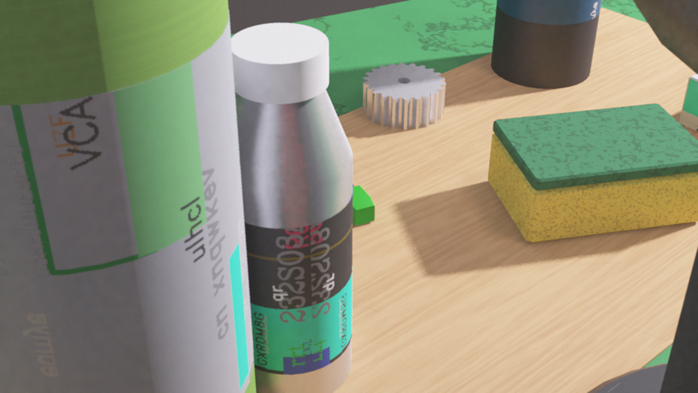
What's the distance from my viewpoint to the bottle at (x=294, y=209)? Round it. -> 11 in
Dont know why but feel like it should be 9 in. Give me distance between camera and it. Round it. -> 11 in
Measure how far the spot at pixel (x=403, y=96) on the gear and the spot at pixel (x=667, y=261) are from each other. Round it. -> 6 in
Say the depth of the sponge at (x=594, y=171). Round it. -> 16 in
